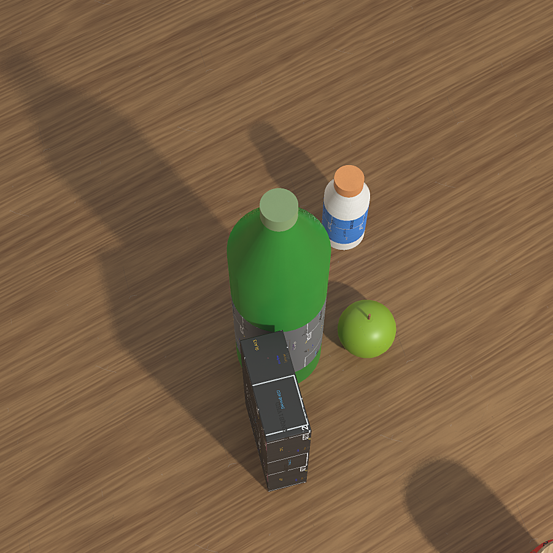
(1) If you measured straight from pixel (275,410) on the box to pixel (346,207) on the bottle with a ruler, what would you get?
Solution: 26.8 cm
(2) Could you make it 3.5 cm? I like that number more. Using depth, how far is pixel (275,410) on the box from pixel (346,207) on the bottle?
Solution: 26.8 cm
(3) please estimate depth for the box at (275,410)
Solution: 88 cm
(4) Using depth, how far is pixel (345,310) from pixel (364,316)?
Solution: 2.7 cm
